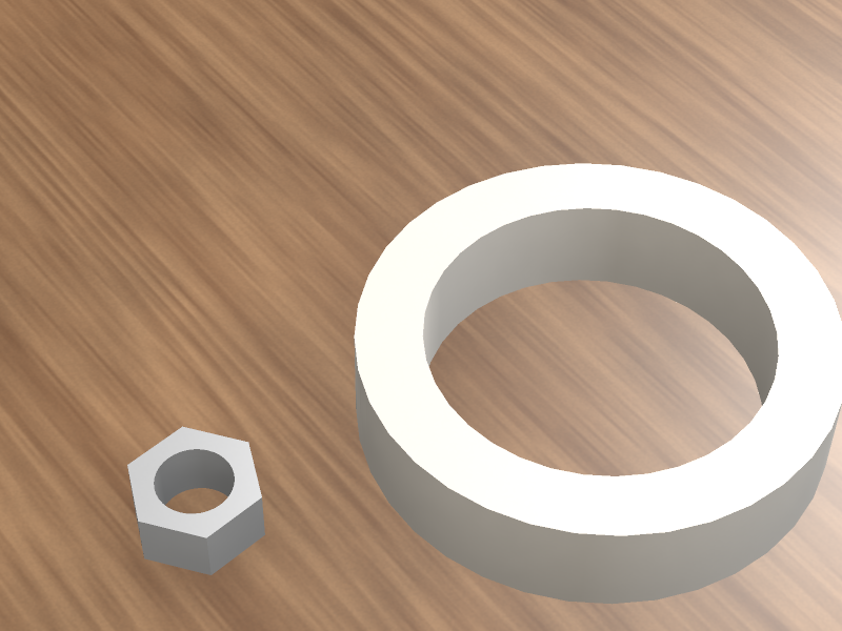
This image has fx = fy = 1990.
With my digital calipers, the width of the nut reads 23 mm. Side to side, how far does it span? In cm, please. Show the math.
Physical size ≈ 2.3 cm (as stated)
So the width is 2.3 cm.
